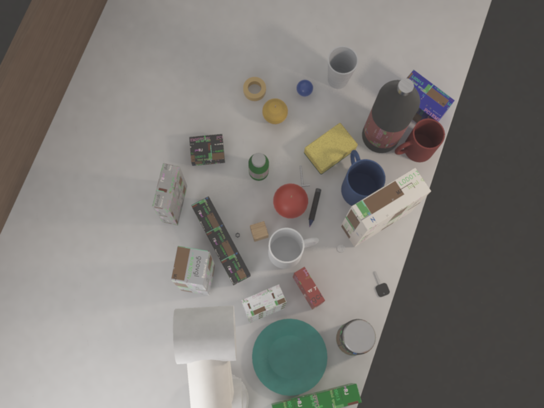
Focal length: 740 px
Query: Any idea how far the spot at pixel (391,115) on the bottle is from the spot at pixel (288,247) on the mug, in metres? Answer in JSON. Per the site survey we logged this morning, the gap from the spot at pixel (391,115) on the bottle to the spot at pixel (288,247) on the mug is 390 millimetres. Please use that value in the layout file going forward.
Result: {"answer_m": 0.39}
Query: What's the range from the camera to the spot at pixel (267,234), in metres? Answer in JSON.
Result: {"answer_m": 1.66}
